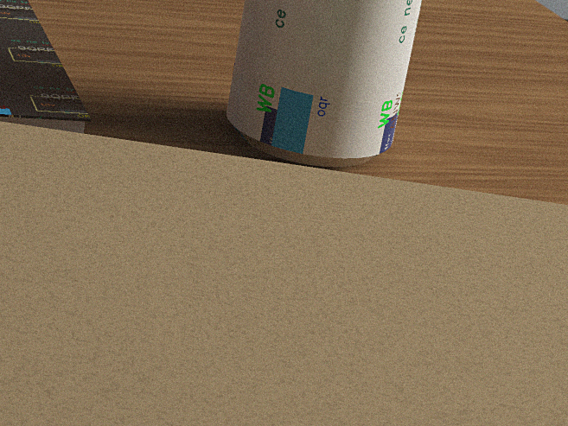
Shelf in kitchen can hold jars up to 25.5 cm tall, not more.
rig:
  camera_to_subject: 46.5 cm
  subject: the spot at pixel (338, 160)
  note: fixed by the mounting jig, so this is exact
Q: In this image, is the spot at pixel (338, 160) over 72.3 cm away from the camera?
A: no
